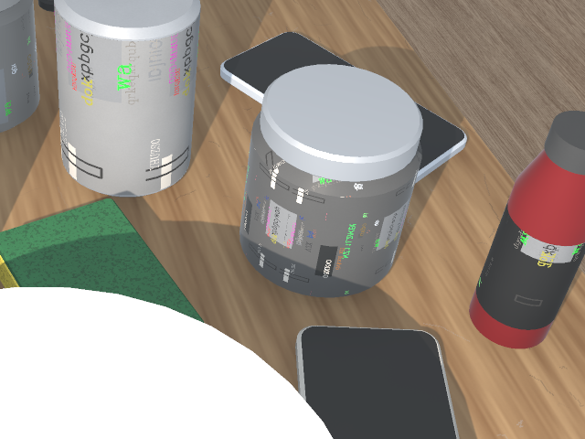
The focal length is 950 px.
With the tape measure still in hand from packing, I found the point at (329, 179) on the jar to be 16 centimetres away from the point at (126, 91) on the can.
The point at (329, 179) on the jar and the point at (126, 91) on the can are 16 centimetres apart.
